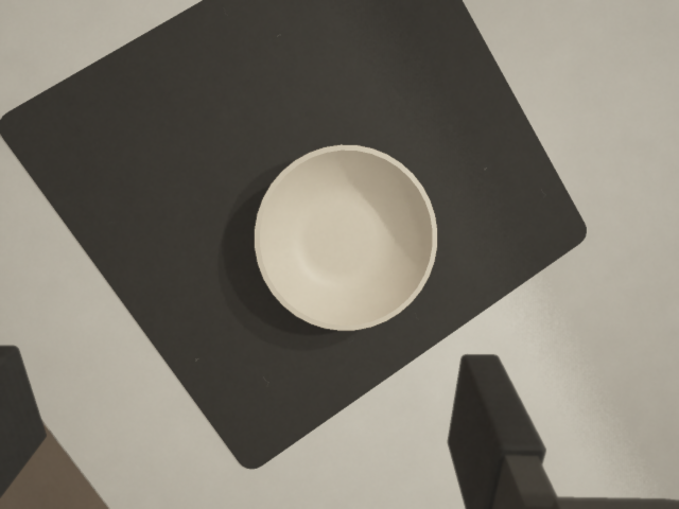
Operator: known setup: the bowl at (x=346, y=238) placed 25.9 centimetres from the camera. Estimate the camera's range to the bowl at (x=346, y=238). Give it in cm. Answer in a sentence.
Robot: The camera is 25.9 cm from the bowl at (x=346, y=238).
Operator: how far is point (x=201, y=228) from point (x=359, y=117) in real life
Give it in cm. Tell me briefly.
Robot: Straight line: 10.8 cm.
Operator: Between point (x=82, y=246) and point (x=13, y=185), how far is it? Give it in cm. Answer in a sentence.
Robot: It comes to 4.5 cm.
